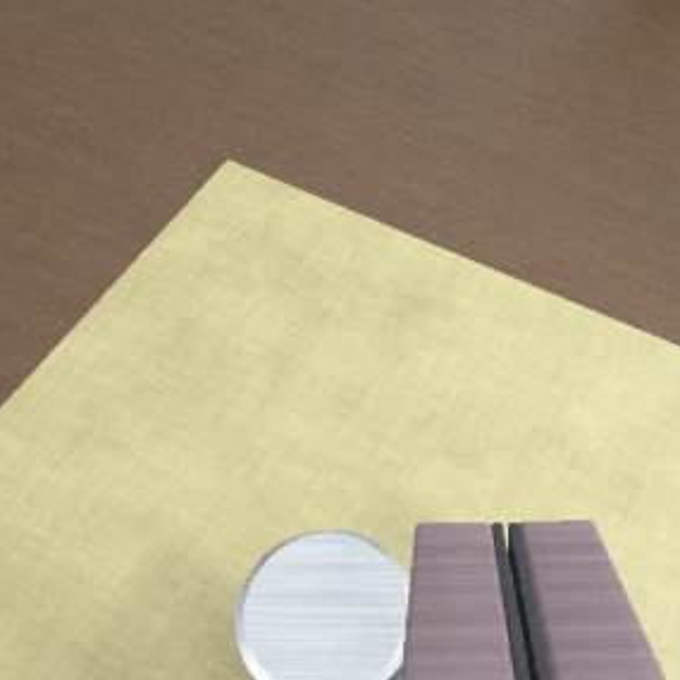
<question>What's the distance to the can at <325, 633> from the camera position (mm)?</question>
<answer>approximately 315 mm</answer>
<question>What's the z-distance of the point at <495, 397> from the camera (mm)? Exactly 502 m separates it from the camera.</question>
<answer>It looks closer to 502 mm, so I'd double-check that 502 m.</answer>
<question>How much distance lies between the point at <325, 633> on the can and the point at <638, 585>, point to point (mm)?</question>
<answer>approximately 209 mm</answer>
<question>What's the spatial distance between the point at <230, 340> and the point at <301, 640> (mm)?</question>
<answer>approximately 256 mm</answer>
